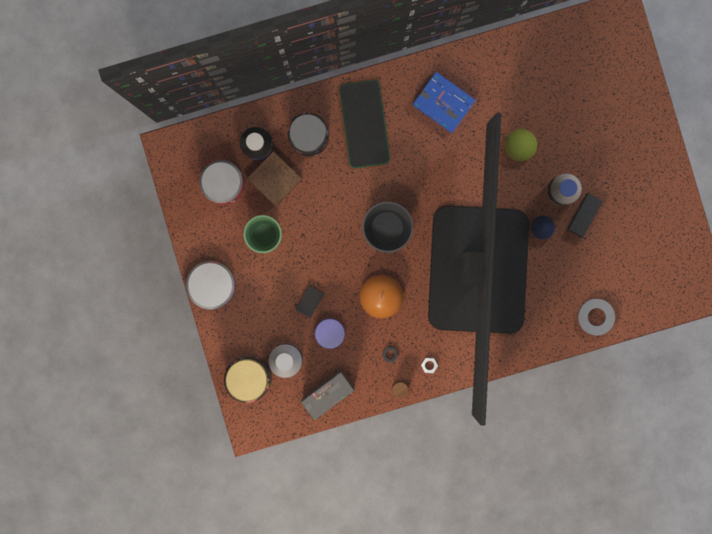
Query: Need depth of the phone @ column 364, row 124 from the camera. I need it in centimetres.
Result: 446 cm
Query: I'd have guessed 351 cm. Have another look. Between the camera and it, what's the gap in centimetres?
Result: 446 cm
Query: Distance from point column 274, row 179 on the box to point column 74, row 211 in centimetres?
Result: 92 cm
